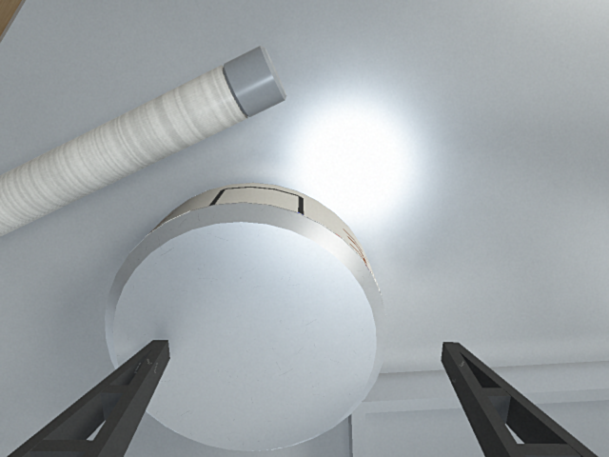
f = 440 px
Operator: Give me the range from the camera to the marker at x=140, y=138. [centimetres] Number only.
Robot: 12.7
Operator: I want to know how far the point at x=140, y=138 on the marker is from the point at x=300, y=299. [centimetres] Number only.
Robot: 6.6
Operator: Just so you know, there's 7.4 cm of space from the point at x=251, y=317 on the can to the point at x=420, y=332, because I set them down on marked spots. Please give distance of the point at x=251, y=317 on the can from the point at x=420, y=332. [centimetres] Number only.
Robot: 7.4
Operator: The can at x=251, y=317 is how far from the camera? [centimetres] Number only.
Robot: 12.5
